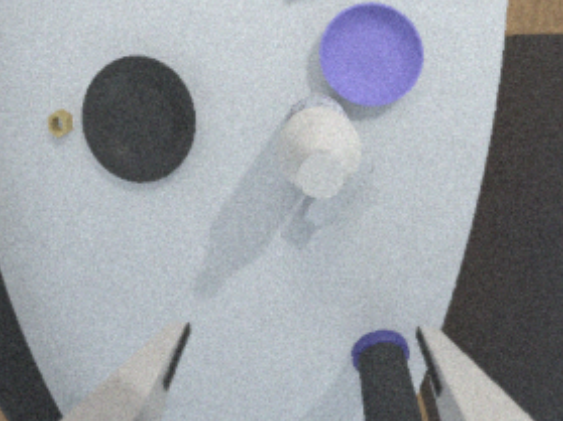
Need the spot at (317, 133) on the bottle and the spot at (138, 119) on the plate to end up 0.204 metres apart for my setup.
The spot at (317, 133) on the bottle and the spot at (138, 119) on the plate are 0.272 metres apart.
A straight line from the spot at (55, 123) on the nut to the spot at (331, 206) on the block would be 0.379 metres long.
